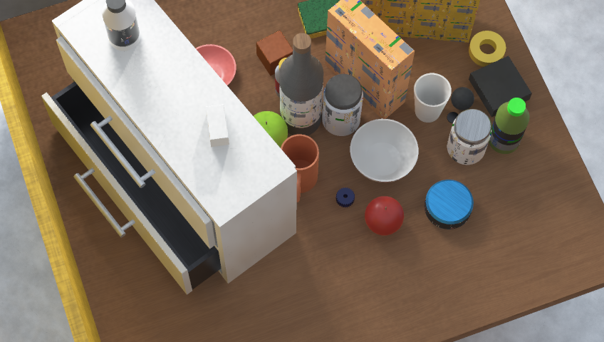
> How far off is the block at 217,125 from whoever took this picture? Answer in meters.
2.03
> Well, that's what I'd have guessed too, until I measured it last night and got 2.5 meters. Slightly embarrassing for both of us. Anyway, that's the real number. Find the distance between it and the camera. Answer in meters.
2.5
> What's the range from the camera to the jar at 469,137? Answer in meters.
2.79
